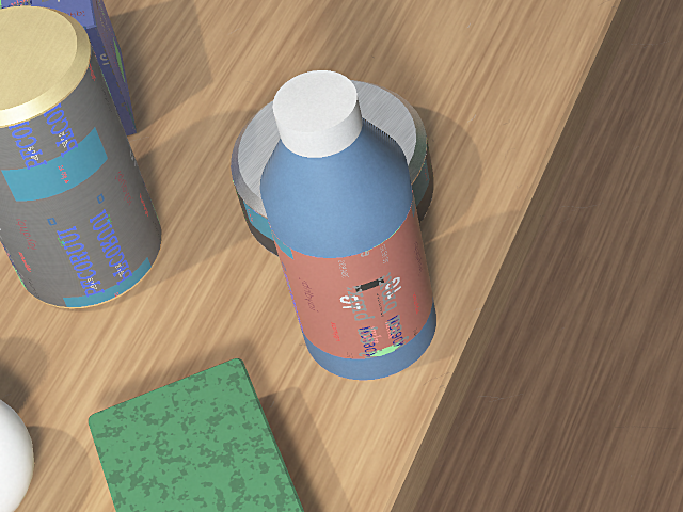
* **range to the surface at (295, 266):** 60.6 cm
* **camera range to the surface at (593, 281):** 144.7 cm
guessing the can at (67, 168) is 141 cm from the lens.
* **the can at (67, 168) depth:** 63.2 cm
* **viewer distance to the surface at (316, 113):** 56.3 cm
